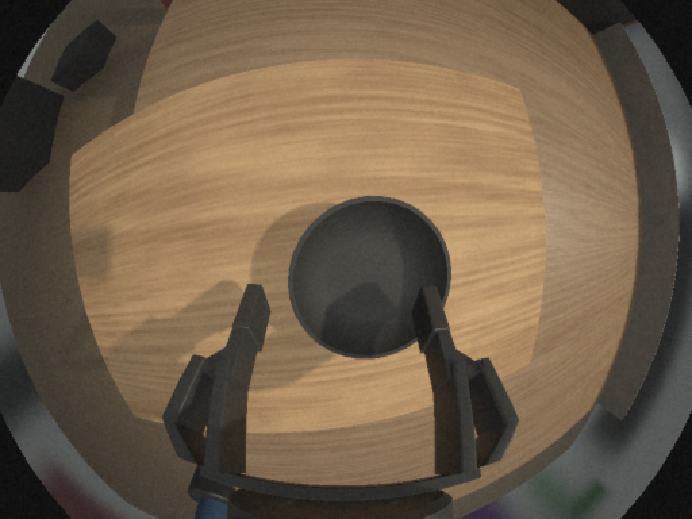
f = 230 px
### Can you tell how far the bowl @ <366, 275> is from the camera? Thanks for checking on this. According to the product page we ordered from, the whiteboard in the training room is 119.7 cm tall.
15.1 cm

